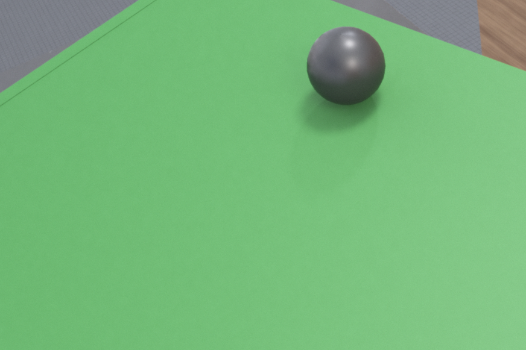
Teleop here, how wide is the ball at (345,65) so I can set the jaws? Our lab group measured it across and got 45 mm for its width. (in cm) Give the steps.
Physical size = 4.5 cm (as stated)
Answer: 4.5 cm
